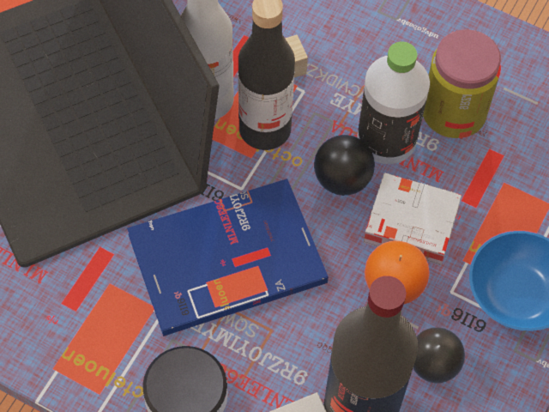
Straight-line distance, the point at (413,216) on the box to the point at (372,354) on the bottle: 12 inches.
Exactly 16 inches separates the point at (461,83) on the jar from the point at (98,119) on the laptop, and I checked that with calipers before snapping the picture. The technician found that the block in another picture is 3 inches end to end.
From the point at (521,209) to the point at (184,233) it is 15 inches.
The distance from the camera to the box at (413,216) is 55 inches.
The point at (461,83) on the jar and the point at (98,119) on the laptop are 16 inches apart.
